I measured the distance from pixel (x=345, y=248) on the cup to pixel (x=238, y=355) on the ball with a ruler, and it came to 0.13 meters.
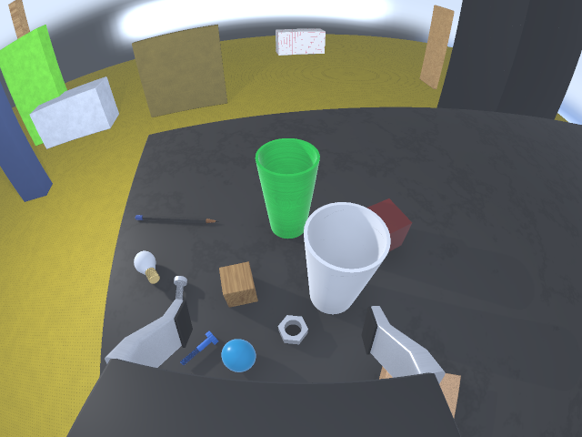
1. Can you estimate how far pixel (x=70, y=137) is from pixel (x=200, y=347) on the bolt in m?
Around 2.263 meters.
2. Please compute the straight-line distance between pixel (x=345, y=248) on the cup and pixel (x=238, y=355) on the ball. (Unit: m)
0.13 meters.
